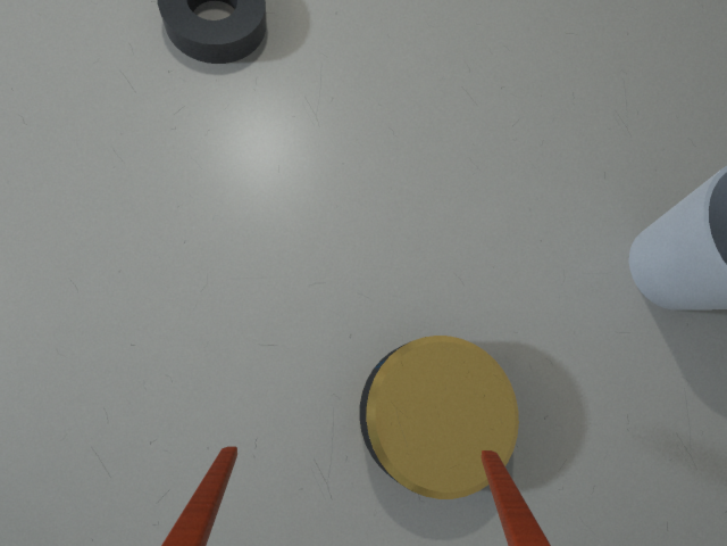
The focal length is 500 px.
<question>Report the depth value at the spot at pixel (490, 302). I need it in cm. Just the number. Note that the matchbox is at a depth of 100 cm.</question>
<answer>32.3</answer>
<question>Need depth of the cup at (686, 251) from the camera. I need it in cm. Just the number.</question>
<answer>28.4</answer>
